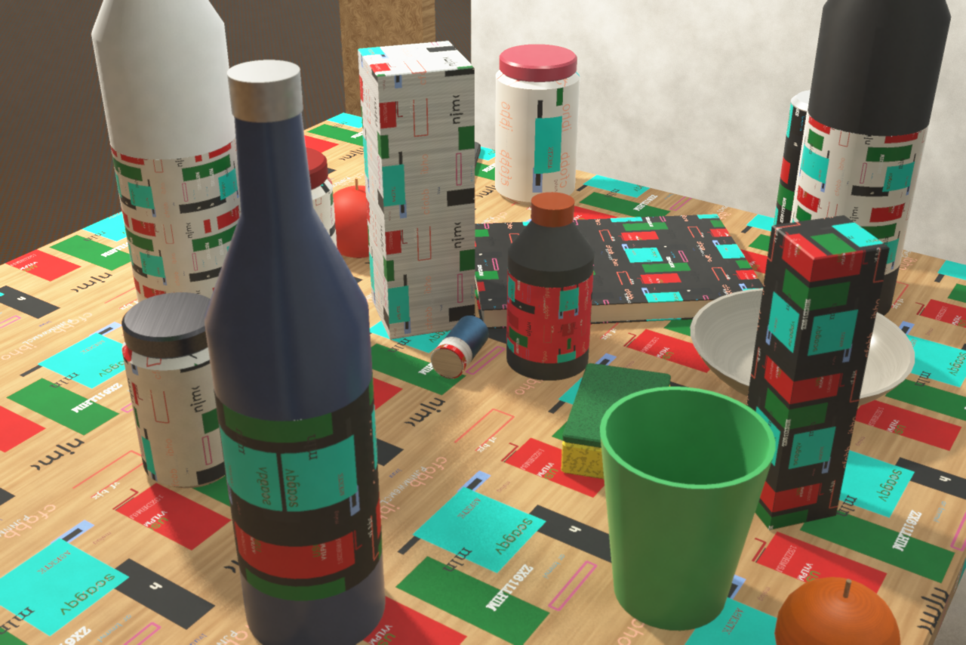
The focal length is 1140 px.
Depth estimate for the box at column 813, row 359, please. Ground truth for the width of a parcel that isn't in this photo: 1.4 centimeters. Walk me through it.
Actual size ≈ 6.2 cm
Endpoints: (751, 364), (863, 380)
Apparent size = √((863 − 751)² + (380 − 364)²) = 113 px
Distance from the camera = focal length × actual size / apparent size = 1140 × 6.2 / 113 = 62.5 cm
